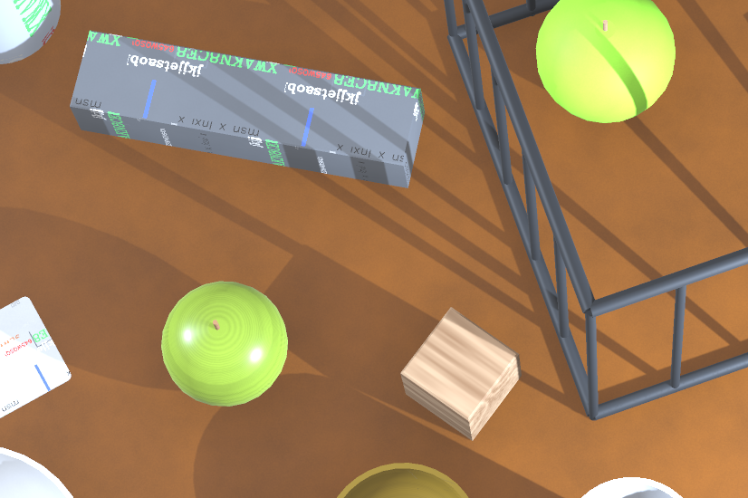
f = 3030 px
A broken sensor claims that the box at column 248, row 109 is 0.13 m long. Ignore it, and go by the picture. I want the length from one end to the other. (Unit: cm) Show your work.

Depth ≈ 163.9 cm
Edge pixels: (77, 78), (419, 139)
Size in the image = sqrt((419 - 77)^2 + (139 - 78)^2) = 347 px
True size = depth * size in the image / focal length = 163.9 * 347 / 3030 = 18.8 cm
